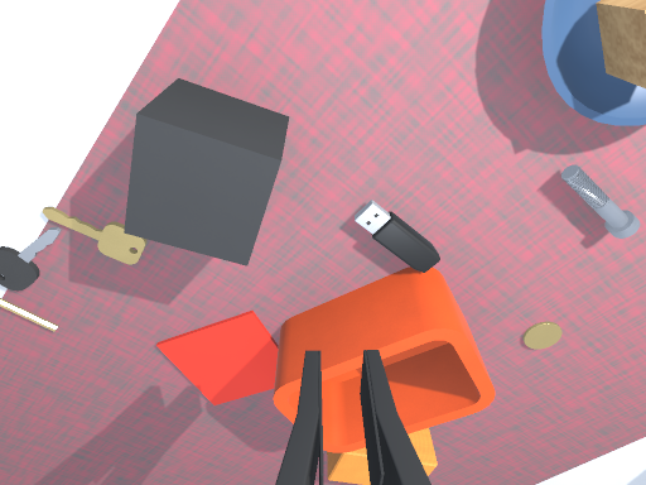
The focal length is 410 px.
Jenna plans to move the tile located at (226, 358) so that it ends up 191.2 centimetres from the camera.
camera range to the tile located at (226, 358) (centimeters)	25.3
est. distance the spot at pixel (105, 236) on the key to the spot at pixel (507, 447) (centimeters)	31.7
